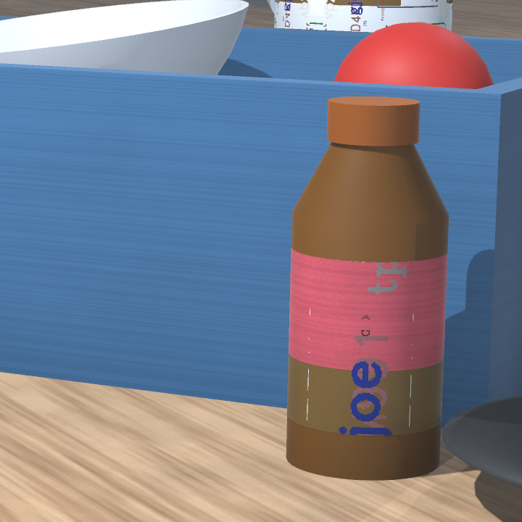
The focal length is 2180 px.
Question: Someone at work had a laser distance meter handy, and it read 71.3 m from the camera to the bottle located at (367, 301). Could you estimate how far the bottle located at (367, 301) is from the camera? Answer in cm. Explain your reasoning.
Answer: 71.3 m can't be right, so I'll go by the picture.
Physical size: about 5.1 cm
Endpoints: (290, 286), (445, 290)
Apparent size = sqrt((445 - 290)^2 + (290 - 286)^2) = 155 px
Distance = focal length * physical size / apparent size = 2180 * 5.1 / 155 = 71.7 cm
